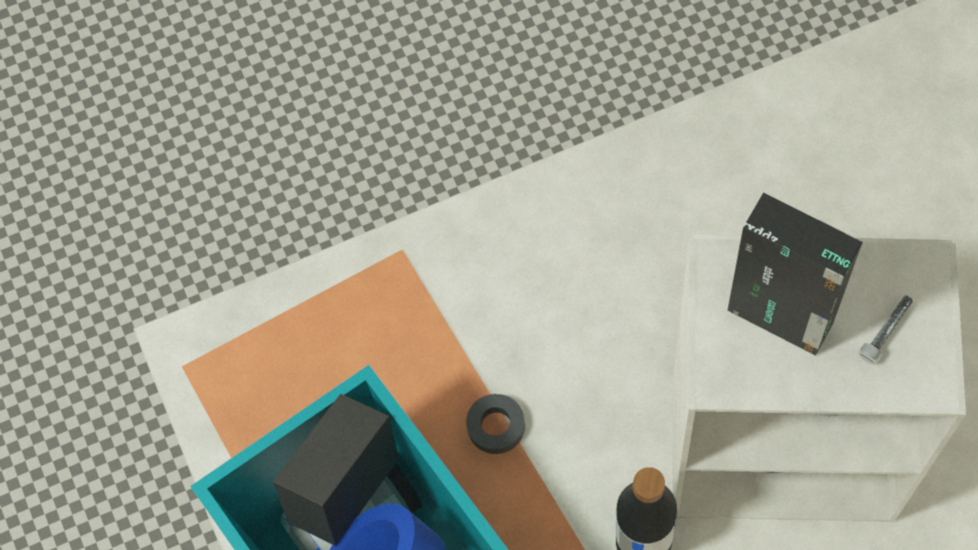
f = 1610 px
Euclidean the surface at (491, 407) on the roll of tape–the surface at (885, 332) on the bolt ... 0.51 metres
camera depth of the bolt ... 1.39 metres
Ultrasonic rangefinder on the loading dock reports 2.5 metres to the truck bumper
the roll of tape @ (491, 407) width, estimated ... 0.06 metres
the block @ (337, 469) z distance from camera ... 1.47 metres
